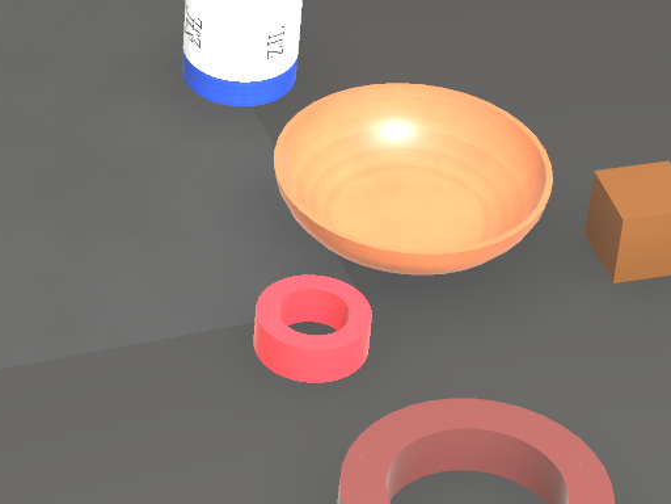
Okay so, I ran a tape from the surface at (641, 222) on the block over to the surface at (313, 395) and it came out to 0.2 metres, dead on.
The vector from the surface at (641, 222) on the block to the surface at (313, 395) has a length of 0.2 metres.
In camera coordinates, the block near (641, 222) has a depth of 1.7 metres.
